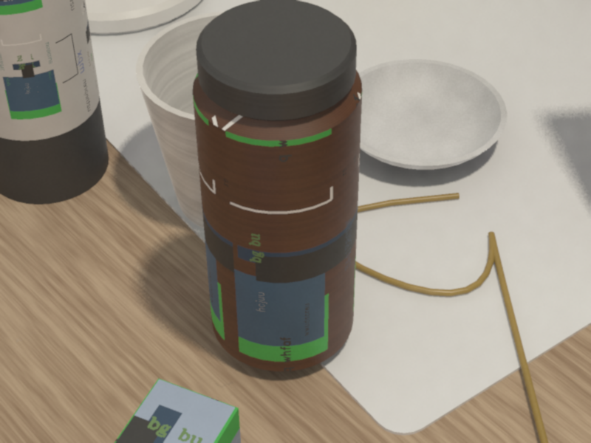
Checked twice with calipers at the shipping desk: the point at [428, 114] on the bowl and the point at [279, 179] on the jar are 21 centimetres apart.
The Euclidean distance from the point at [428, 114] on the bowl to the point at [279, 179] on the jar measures 21 centimetres.
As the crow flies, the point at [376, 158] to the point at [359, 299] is 8 centimetres.
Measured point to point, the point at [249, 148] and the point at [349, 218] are 6 centimetres apart.
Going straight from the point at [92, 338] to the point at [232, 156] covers 14 centimetres.
